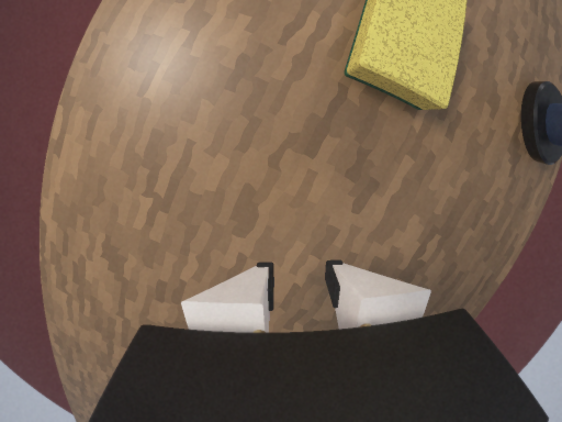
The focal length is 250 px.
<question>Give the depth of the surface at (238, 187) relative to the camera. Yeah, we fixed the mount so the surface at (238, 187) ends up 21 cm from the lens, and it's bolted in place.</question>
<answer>21 cm</answer>
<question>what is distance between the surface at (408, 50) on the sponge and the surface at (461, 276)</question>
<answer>26.3 cm</answer>
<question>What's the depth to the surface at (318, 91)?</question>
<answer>18.8 cm</answer>
